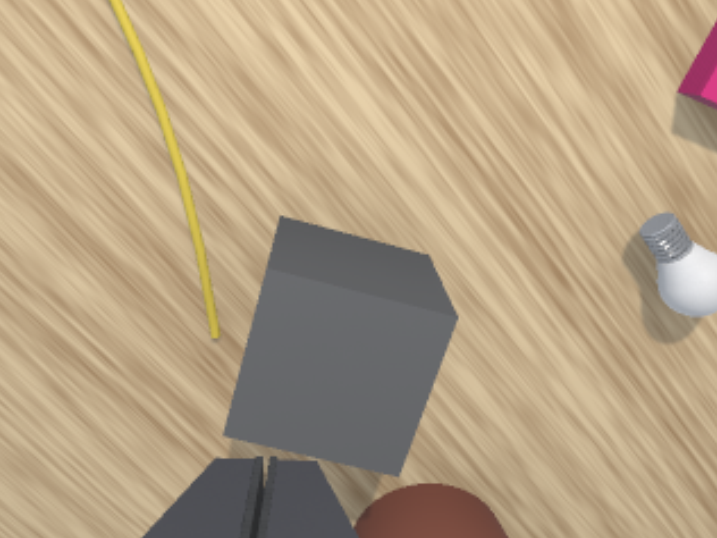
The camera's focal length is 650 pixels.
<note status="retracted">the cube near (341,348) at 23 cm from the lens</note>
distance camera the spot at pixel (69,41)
Seen from the camera, the spot at pixel (69,41) lies at a depth of 19.6 cm.
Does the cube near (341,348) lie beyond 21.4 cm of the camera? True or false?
false
